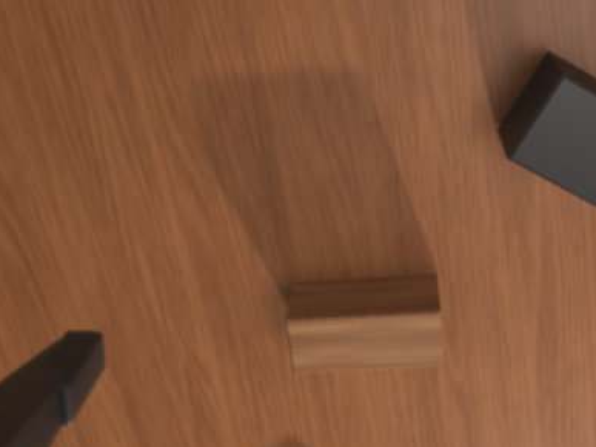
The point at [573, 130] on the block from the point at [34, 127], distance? 251 mm
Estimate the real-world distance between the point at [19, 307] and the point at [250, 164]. 152 mm
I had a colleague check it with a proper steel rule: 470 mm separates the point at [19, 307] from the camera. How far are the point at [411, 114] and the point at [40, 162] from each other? 182 mm
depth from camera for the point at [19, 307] 470 mm
